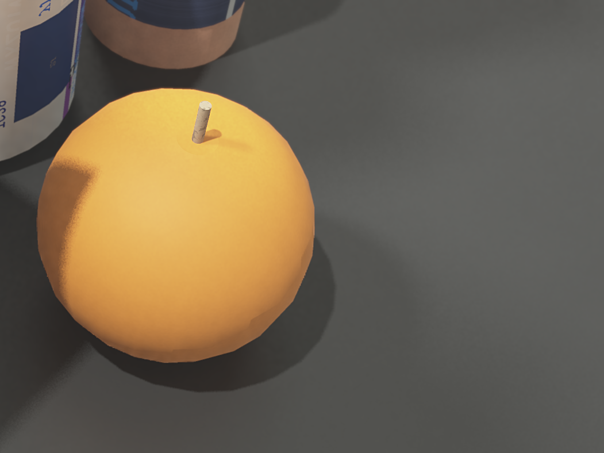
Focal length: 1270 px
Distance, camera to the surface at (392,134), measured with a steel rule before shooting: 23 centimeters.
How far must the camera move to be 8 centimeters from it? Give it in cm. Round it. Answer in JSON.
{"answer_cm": 15}
